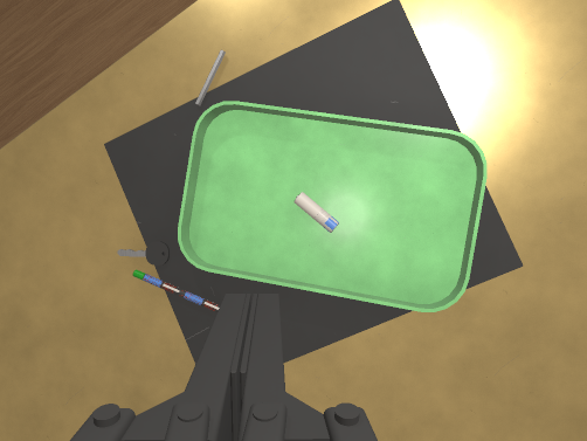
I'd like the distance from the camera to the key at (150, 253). Approximately 19.3 in.
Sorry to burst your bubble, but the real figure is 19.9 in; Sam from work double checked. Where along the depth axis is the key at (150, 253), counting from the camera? The answer is 19.9 in.
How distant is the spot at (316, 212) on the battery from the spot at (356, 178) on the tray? 2.2 in
